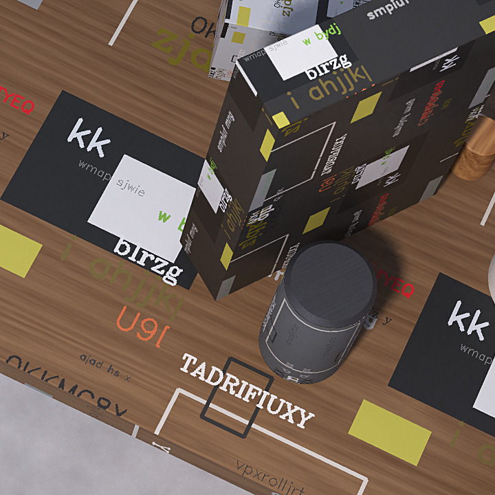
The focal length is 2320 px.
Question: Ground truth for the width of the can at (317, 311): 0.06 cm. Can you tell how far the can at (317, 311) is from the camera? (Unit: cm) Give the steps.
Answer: 0.06 cm can't be right, so I'll go by the picture.
True span ≈ 6.4 cm
Edge pixels: (276, 291), (358, 332)
Span in the image = √((358 − 276)² + (332 − 291)²) = 92 px
Depth = focal length × true span ÷ span in the image = 2320 × 6.4 ÷ 92 = 161.4 cm
